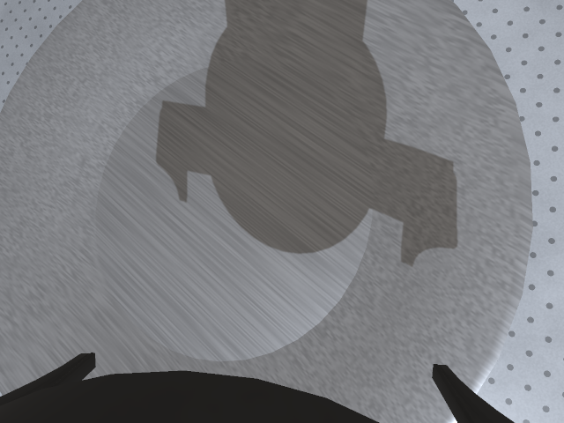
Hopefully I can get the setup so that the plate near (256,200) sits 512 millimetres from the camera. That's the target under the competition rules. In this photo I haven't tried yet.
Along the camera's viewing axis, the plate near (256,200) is 154 millimetres out.
